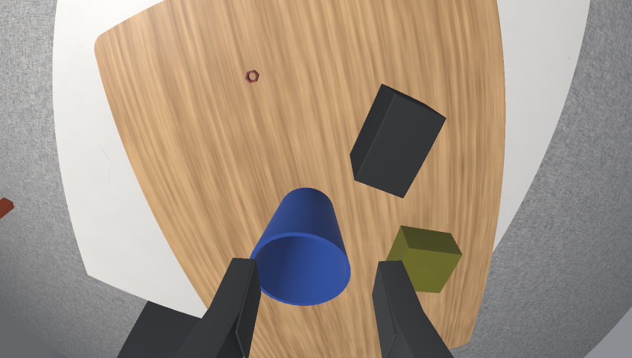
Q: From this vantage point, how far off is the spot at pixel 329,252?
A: about 25.4 centimetres
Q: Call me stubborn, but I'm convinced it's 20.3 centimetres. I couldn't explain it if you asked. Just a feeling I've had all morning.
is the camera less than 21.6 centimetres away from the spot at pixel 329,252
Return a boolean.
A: false
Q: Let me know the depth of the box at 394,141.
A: about 19.4 centimetres
